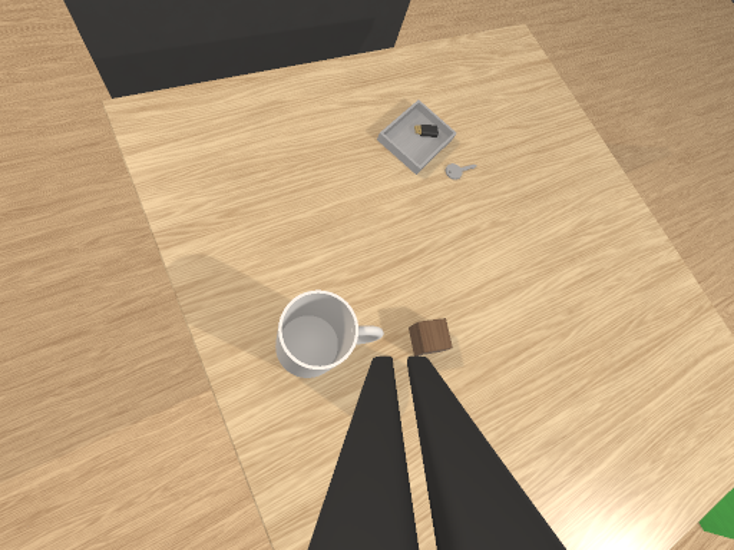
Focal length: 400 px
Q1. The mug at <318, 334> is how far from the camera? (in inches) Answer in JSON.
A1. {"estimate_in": 18.5}

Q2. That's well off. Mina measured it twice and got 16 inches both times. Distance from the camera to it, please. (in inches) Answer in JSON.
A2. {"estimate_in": 16}

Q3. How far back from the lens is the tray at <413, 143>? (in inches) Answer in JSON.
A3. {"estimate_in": 20.3}

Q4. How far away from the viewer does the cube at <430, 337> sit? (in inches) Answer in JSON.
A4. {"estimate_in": 15.9}

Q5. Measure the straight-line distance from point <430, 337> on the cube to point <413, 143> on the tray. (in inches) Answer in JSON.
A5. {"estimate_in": 10.2}

